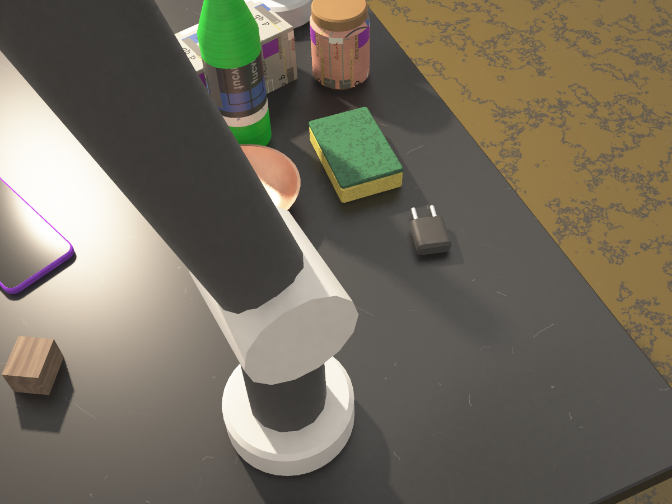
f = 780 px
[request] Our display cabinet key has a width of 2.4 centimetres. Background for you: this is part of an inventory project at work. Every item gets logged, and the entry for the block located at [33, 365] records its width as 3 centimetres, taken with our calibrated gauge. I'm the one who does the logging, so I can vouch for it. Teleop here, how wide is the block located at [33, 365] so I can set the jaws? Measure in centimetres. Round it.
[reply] 3
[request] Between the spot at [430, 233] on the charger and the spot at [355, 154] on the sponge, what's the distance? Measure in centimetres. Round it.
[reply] 9
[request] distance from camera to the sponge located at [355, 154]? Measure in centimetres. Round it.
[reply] 59
